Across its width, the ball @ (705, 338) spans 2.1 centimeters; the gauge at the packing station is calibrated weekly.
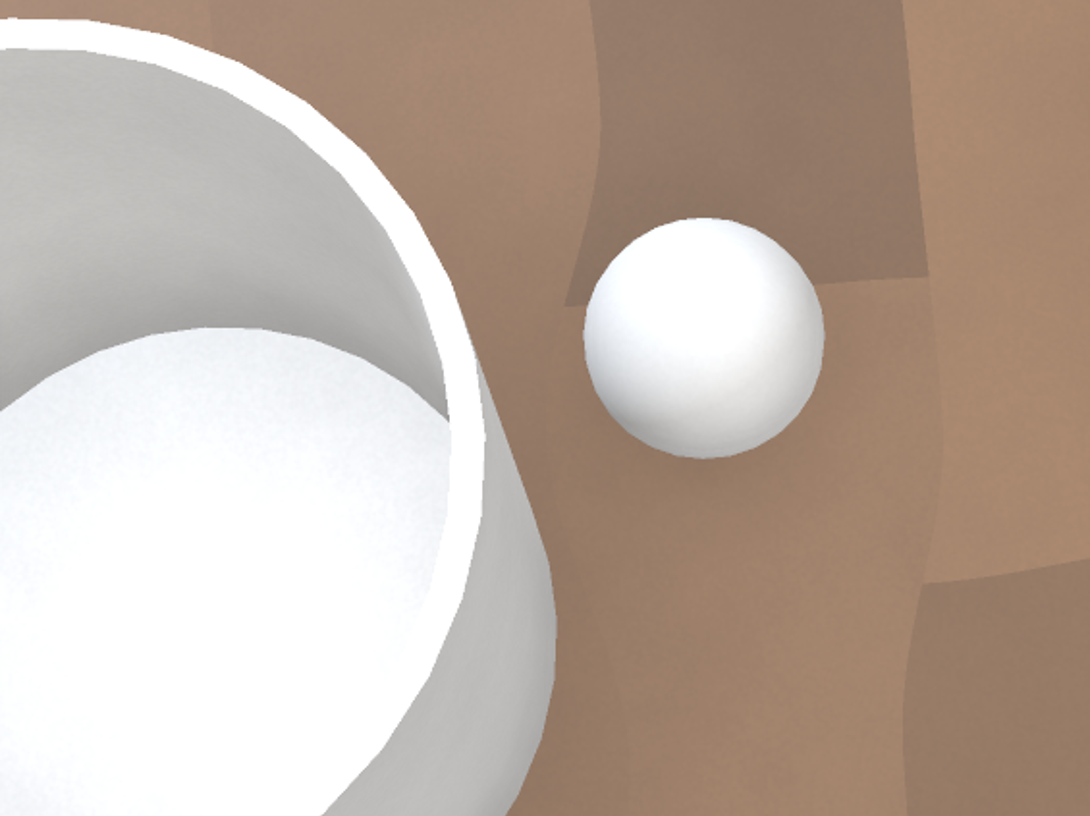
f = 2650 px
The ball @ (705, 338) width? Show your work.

True span ≈ 2.1 cm (given)
So the width is 2.1 cm.
